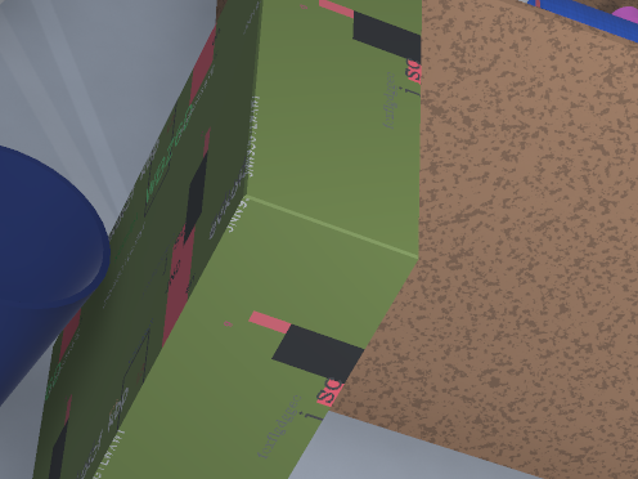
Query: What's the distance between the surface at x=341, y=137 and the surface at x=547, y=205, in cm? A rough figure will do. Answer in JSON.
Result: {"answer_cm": 20}
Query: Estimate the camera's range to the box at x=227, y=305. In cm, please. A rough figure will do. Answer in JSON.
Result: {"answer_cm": 100}
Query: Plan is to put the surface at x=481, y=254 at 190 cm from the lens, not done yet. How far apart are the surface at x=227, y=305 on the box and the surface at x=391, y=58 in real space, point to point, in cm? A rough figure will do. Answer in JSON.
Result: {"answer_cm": 12}
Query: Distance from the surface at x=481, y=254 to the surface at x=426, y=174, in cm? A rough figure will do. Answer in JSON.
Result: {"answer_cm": 5}
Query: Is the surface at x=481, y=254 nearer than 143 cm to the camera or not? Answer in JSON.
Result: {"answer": true}
